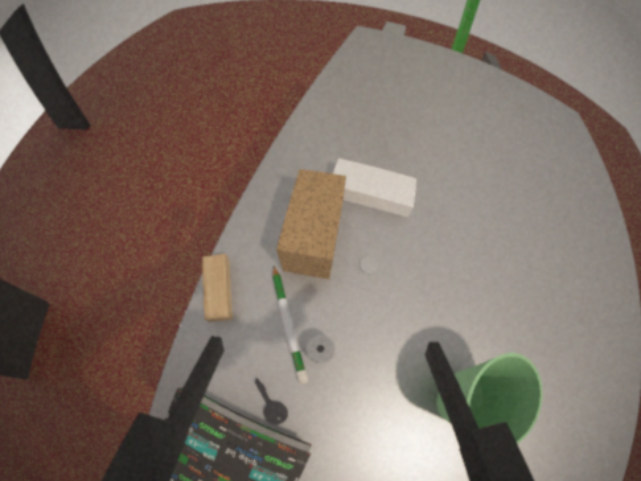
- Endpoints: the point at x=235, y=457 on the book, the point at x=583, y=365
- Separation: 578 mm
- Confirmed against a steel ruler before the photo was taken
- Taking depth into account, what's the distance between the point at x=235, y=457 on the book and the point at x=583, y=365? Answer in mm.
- 578 mm
